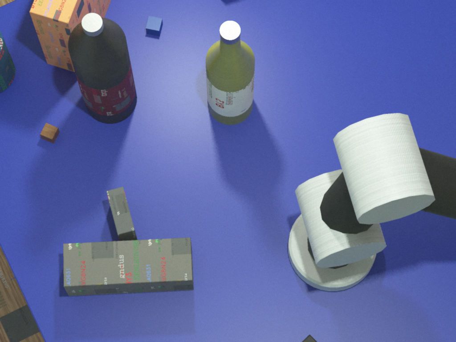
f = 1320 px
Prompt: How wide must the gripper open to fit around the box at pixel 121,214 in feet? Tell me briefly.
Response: Close to 0.1 feet.

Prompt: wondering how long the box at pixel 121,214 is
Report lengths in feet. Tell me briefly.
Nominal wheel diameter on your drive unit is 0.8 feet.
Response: 0.3 feet, roughly.

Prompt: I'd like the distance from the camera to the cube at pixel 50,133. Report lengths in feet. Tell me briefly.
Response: About 7.1 feet from the camera.

